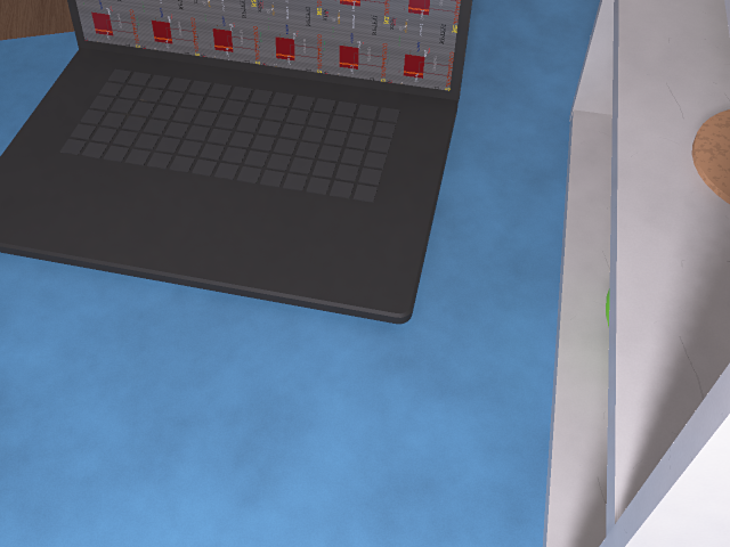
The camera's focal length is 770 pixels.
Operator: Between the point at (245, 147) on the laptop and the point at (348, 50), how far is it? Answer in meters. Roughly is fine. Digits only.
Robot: 0.12
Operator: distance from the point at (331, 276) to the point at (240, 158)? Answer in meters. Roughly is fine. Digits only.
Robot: 0.14
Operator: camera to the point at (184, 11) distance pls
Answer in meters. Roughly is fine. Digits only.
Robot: 0.68
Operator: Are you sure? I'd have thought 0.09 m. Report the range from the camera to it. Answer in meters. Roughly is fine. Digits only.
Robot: 0.68
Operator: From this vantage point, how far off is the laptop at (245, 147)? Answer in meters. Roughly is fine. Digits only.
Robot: 0.64
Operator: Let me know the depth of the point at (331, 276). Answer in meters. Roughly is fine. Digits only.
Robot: 0.56
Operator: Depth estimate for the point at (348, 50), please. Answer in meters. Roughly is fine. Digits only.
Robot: 0.67
